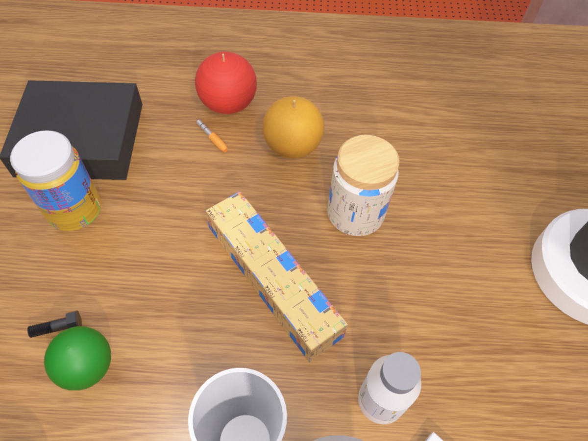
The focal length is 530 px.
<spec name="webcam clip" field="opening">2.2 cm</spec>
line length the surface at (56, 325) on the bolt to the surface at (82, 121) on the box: 24.1 cm
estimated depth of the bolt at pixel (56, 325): 51.6 cm
